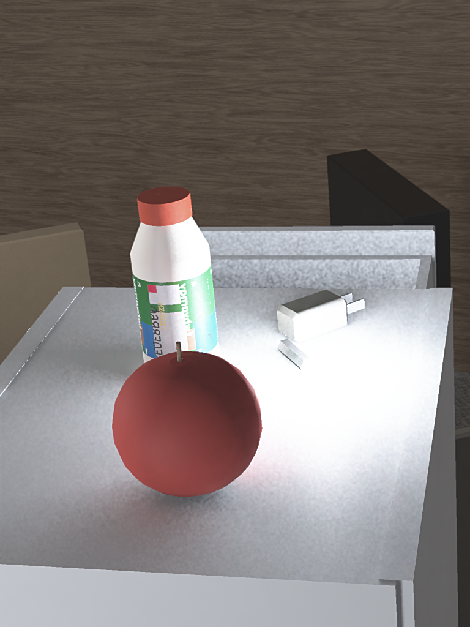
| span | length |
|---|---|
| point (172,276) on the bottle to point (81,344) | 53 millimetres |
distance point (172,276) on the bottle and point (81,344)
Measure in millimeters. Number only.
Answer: 53
